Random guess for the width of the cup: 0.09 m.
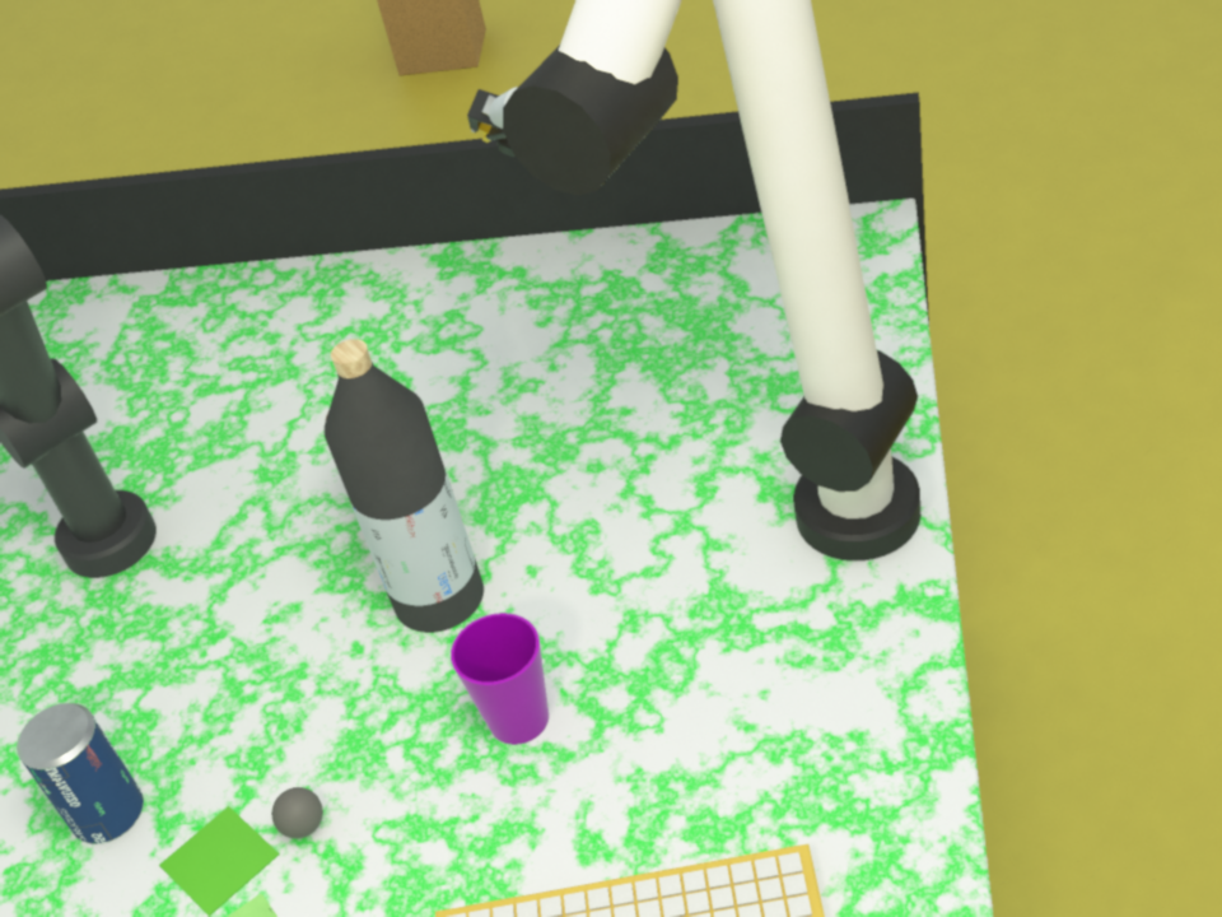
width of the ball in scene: 0.04 m.
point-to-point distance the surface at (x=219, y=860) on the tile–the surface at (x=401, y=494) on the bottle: 0.34 m.
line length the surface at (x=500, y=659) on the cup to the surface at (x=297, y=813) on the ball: 0.21 m.
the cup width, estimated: 0.07 m.
